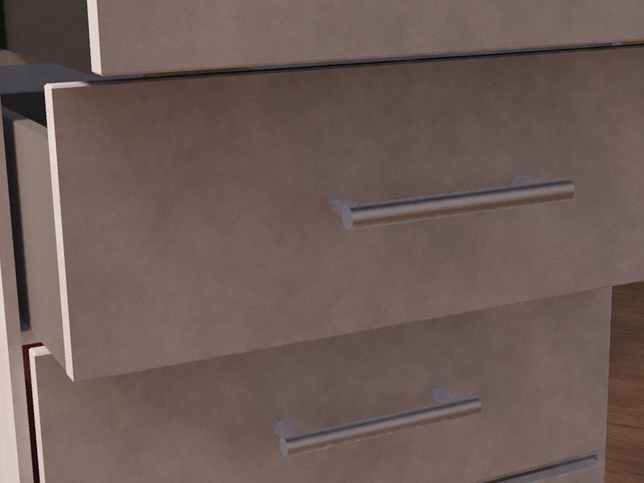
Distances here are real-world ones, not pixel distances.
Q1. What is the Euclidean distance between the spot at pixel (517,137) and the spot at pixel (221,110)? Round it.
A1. 16 cm

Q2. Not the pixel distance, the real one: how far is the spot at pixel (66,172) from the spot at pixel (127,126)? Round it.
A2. 3 cm

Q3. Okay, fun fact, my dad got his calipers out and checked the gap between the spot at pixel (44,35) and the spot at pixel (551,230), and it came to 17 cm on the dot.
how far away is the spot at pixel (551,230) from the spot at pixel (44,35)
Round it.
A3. 17 cm

